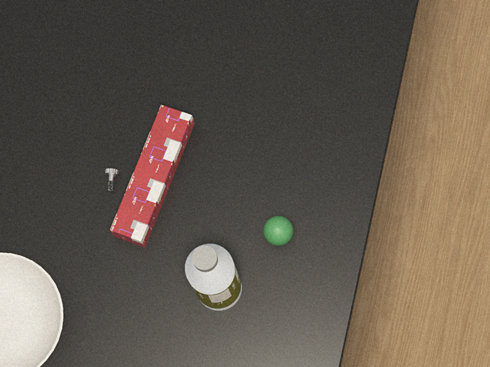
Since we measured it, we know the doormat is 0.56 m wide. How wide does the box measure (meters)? 0.05 m
